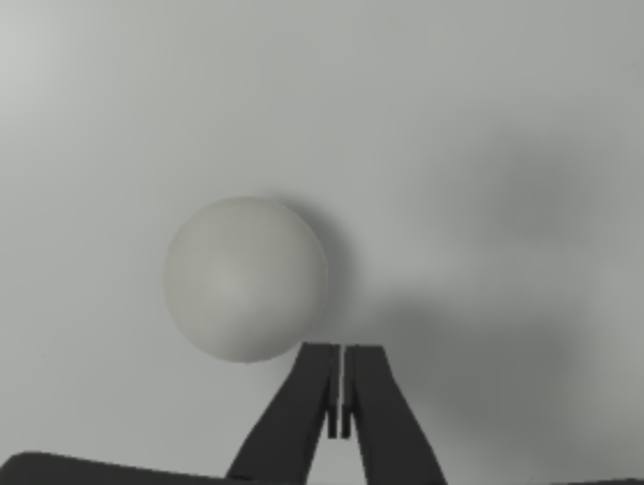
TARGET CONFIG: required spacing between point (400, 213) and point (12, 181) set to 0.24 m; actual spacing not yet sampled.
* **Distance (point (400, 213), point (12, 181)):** 0.18 m
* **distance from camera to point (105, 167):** 0.24 m
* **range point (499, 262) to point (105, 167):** 0.2 m
